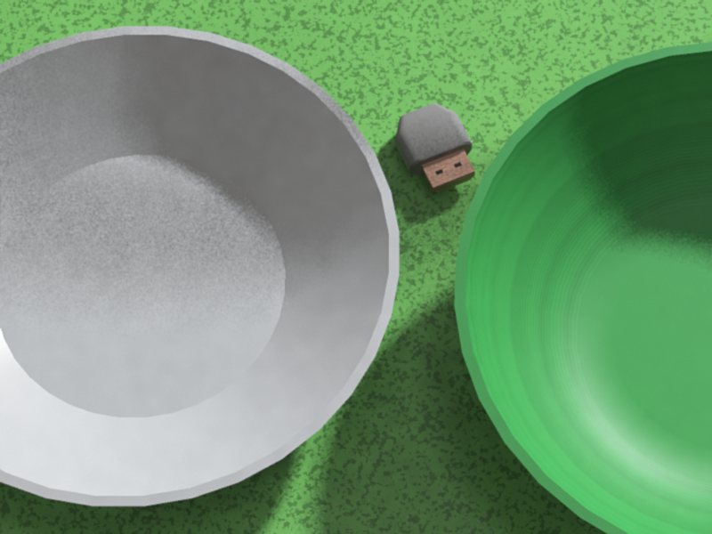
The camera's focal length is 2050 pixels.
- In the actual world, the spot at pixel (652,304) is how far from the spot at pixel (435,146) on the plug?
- Around 3.2in.
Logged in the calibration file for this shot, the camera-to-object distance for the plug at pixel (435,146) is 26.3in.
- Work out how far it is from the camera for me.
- That's 26.3in.
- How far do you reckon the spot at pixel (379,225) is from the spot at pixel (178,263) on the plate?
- It comes to 2.7in.
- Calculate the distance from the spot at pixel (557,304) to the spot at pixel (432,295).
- Straight line: 1.6in.
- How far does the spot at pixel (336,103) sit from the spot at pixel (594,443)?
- Straight line: 5.4in.
